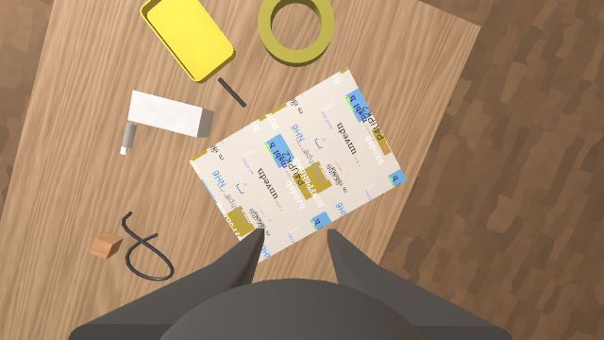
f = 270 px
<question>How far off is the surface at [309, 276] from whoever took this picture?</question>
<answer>466mm</answer>
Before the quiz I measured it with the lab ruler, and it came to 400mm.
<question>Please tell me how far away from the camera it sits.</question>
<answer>400mm</answer>
